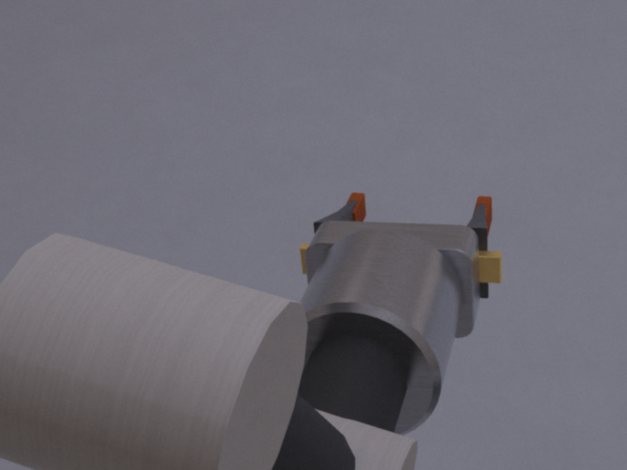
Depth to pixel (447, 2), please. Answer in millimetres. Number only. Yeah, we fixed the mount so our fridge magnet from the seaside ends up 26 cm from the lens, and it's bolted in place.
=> 1343
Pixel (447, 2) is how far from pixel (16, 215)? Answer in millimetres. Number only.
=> 600
